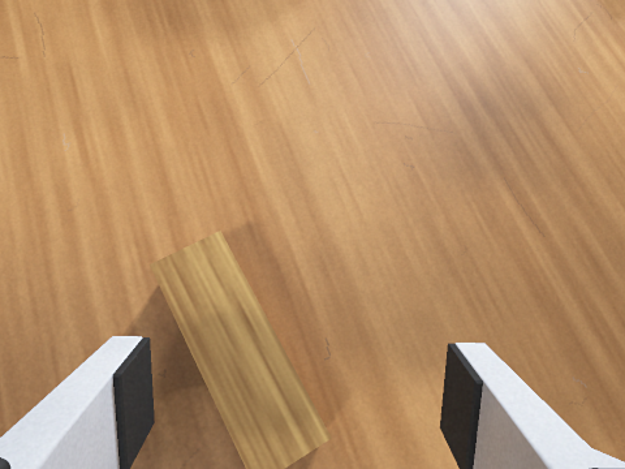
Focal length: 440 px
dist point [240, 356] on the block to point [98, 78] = 107 mm
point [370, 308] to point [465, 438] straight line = 47 mm
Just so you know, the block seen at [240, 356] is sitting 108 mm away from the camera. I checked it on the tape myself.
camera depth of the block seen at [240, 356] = 108 mm
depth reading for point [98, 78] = 149 mm
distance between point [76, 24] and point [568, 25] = 189 mm
